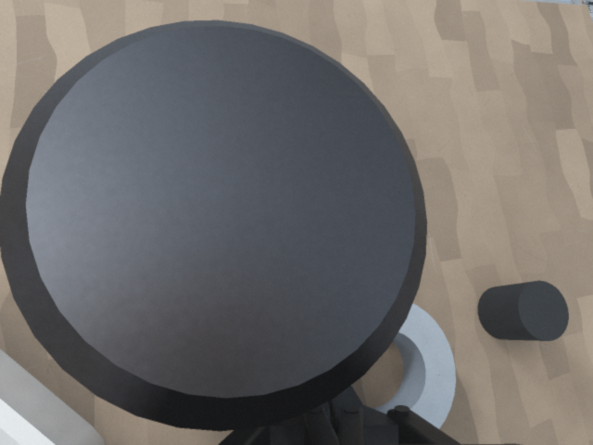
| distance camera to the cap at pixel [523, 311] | 179 mm. |
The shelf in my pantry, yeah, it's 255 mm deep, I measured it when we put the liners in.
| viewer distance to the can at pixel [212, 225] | 49 mm. |
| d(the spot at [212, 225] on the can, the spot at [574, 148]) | 260 mm. |
